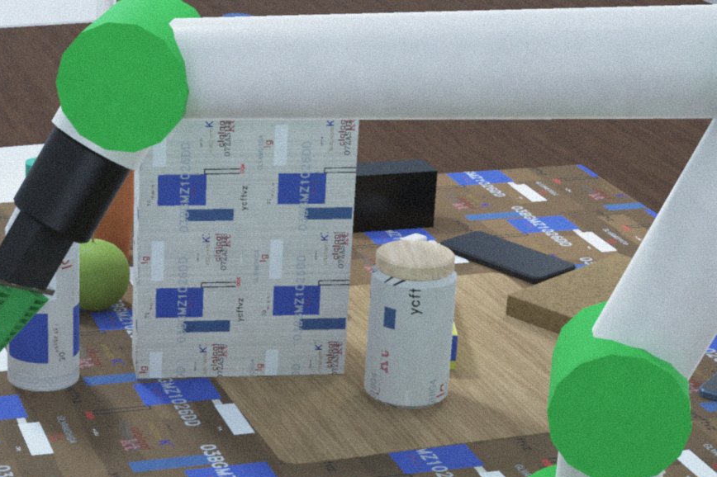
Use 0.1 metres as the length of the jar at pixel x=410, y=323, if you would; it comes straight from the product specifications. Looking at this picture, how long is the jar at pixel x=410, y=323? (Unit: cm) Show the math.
Physical size ≈ 10.0 cm (from the question)
Answer: 10.0 cm
